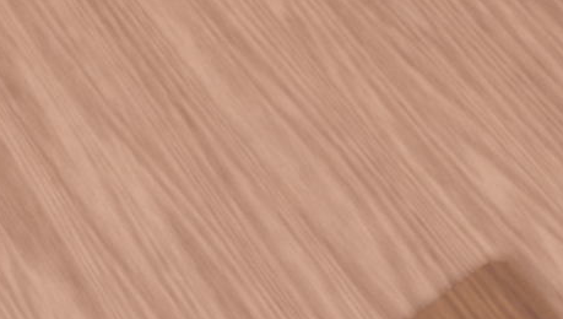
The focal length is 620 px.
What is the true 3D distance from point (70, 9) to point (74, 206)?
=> 12.8 cm.
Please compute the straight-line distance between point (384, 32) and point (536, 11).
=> 9 cm.
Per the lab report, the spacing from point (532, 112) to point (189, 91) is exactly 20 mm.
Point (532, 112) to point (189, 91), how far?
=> Roughly 19.9 cm. The 20 mm figure must have the wrong number or unit.
